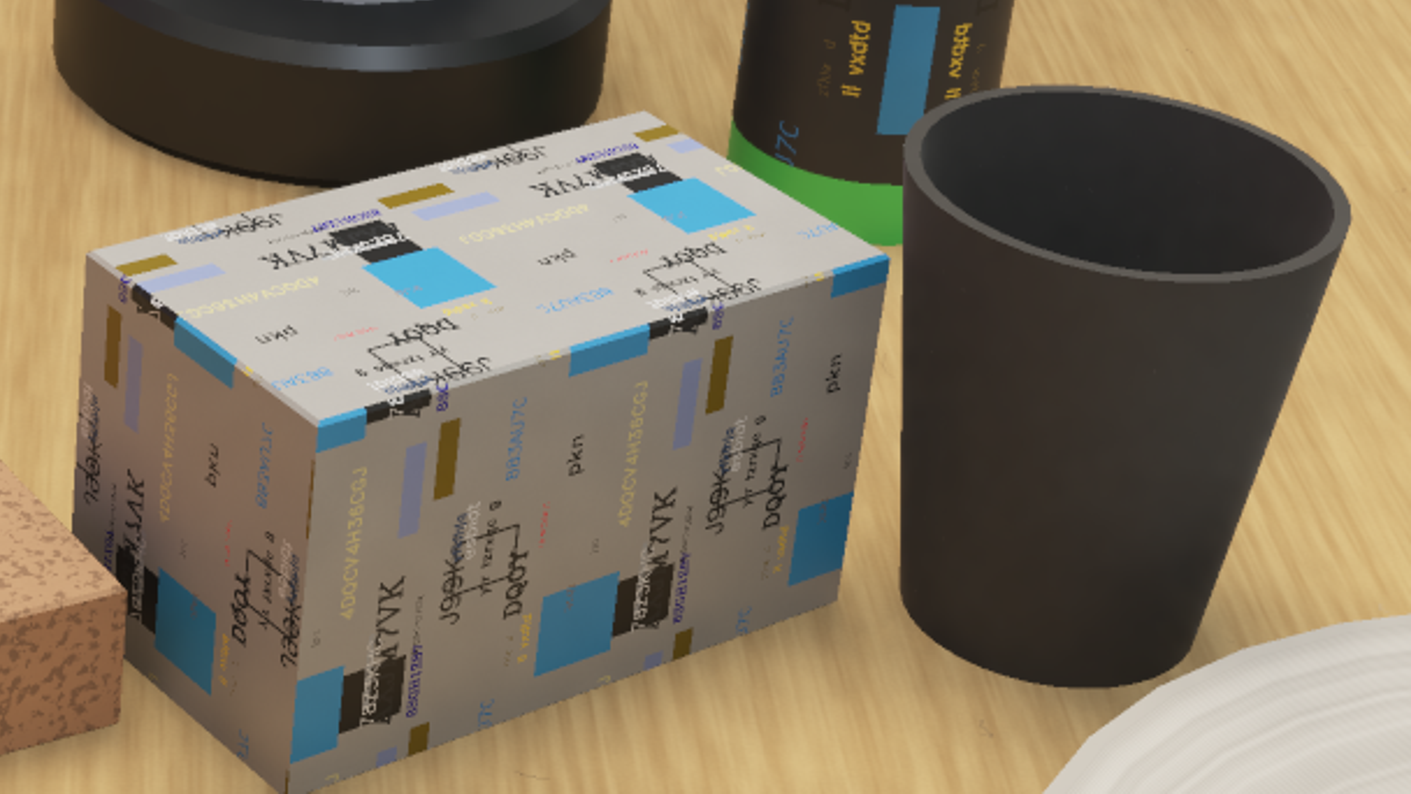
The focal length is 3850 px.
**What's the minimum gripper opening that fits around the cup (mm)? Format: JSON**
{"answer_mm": 68}

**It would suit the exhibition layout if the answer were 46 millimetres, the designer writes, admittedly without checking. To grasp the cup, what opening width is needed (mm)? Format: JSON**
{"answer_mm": 68}

